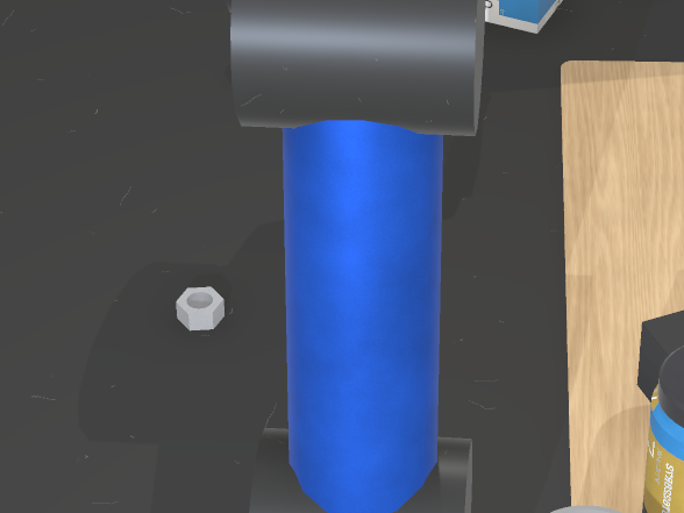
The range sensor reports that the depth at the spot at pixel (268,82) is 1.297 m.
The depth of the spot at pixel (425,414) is 1.434 m.
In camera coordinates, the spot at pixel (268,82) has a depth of 1.297 m.
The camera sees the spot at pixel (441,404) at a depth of 1.783 m.
